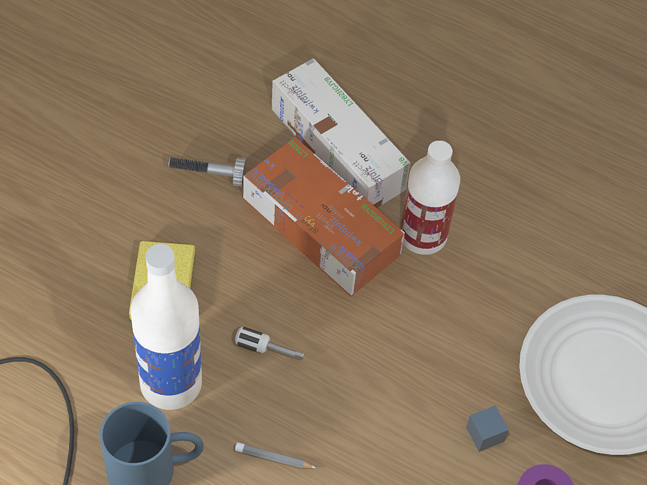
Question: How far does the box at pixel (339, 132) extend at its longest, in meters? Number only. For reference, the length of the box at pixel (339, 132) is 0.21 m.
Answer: 0.21

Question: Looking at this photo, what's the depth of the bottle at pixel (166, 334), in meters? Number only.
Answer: 1.51

